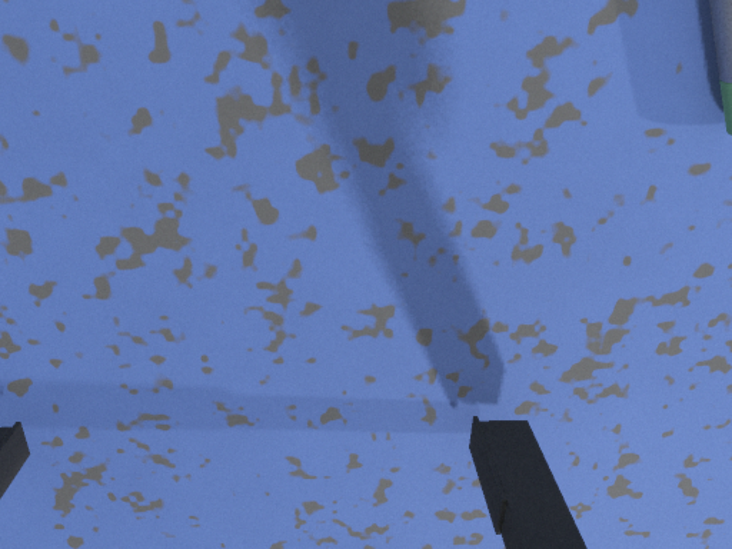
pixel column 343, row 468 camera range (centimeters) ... 14.4
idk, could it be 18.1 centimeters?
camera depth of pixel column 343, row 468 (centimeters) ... 14.4
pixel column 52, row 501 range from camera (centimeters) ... 14.6
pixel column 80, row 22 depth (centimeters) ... 9.6
